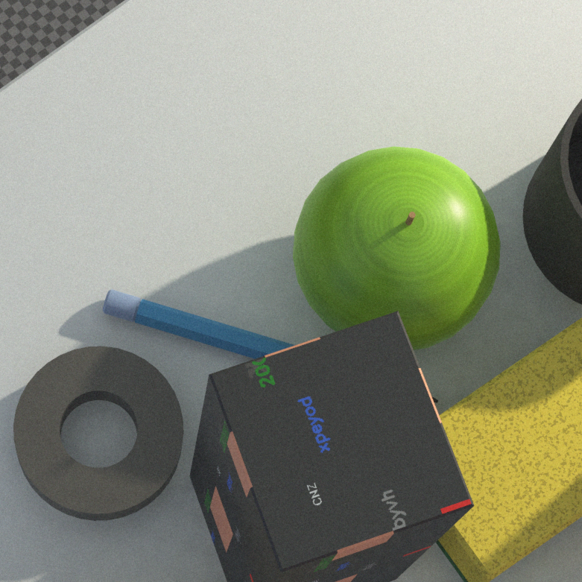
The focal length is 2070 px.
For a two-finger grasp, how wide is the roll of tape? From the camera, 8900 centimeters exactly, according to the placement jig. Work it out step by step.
8900 centimeters can't be right, so I'll go by the picture.
Depth ≈ 84.5 cm
Edges: (13, 433), (182, 433)
Size in pixels = 182 − 13 = 169 px
True size = depth × size in pixels ÷ focal length = 84.5 × 169 ÷ 2070 = 6.9 cm
